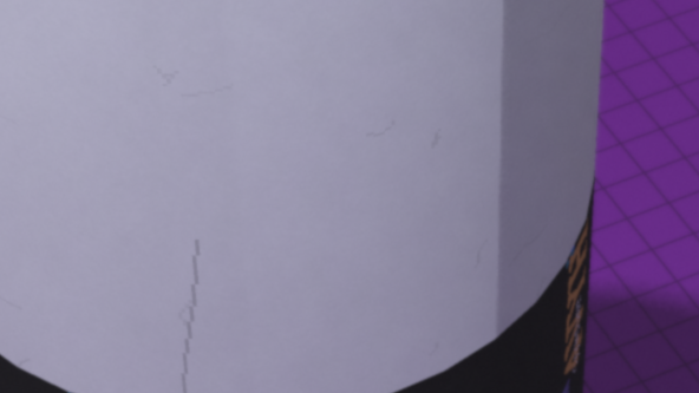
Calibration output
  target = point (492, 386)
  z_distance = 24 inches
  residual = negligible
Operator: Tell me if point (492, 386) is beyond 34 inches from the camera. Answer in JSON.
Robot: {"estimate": false}
